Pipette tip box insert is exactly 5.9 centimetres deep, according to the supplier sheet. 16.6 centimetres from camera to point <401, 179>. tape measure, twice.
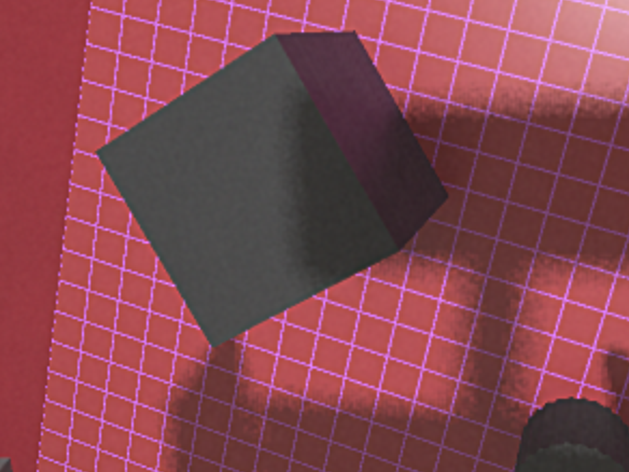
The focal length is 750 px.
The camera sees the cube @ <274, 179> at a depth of 15.2 centimetres.
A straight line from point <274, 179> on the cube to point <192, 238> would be 2.3 centimetres long.
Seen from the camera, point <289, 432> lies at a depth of 22.7 centimetres.
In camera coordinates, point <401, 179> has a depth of 16.6 centimetres.
